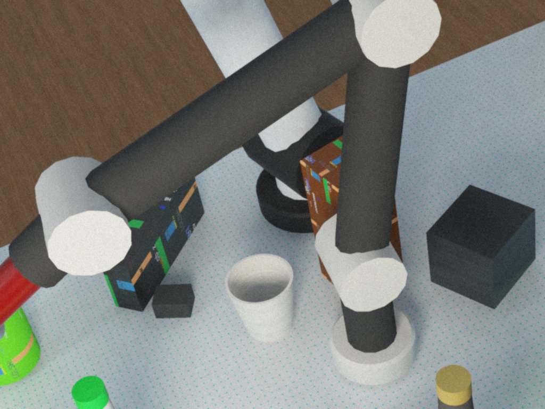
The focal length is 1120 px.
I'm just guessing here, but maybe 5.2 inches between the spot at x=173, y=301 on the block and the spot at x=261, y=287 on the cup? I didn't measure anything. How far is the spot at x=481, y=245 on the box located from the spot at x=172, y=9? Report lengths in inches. 95.6 inches
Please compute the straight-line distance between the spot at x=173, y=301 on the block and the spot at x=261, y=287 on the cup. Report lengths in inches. 4.3 inches
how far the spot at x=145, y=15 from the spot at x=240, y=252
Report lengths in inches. 87.6 inches
